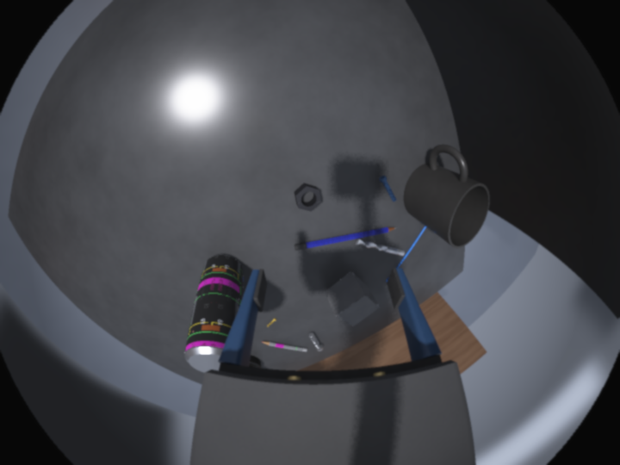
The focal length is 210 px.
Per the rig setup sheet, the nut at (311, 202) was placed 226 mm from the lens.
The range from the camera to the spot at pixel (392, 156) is 226 mm.
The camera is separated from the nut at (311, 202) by 226 mm.
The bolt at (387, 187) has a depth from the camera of 237 mm.
